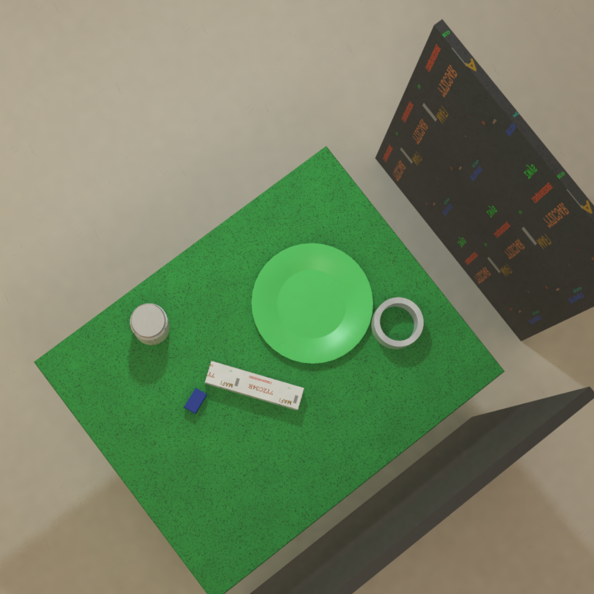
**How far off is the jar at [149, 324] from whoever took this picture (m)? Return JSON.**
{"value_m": 2.24}

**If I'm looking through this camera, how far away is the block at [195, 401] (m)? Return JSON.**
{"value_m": 2.3}

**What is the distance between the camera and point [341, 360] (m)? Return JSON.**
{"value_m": 2.35}

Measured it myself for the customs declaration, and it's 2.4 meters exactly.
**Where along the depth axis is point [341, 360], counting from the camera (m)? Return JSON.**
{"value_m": 2.4}

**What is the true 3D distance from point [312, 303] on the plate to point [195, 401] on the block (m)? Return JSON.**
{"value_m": 0.31}

